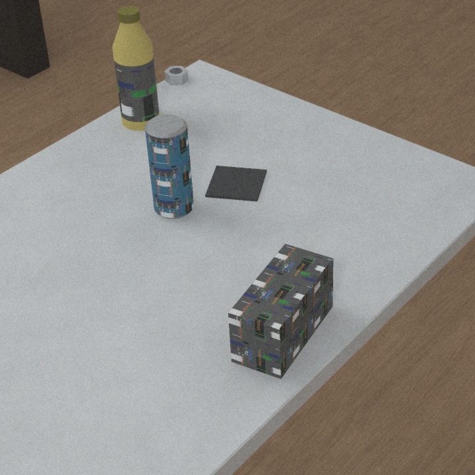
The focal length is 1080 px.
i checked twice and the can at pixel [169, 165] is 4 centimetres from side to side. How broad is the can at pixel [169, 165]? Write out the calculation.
Physical size ≈ 4.0 cm (from the question)
There's nothing to calculate: the width is 4.0 cm.
